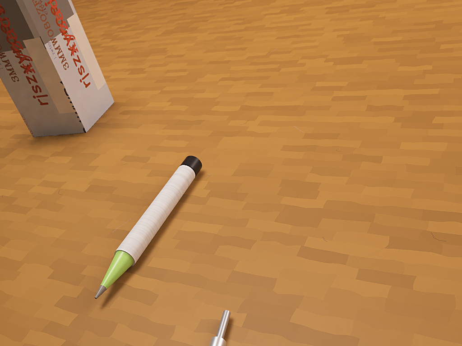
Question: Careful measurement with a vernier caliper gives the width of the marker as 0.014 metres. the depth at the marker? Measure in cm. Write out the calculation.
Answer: True size = 1.4 cm (from the question)
Opposite edges: (137, 221), (154, 234)
Size in pixels = √((154 - 137)² + (234 - 221)²) = 21 px
Focal length ≈ 490 px
Distance from the camera = focal length · true size / size in pixels = 490 · 1.4 / 21 = 32.7 cm
